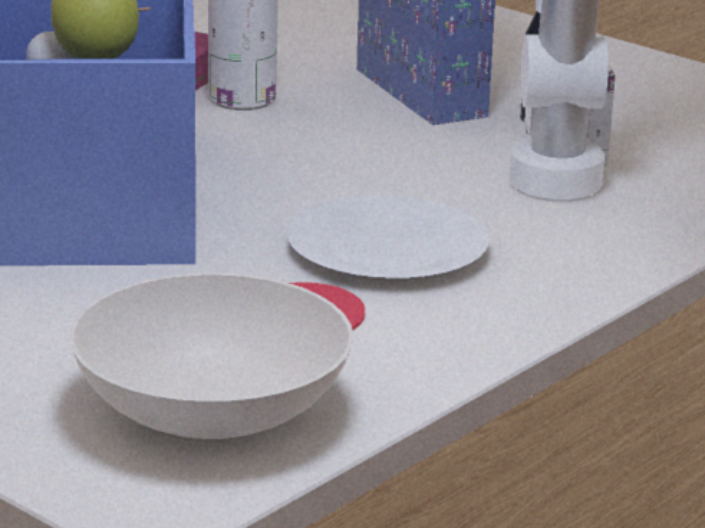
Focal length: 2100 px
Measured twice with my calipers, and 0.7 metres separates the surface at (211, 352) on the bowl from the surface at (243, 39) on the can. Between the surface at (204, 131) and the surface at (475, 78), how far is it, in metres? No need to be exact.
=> 0.3
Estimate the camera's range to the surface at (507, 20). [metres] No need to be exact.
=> 3
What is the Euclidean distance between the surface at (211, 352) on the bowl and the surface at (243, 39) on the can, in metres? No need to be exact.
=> 0.7
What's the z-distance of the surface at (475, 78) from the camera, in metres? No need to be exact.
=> 2.6
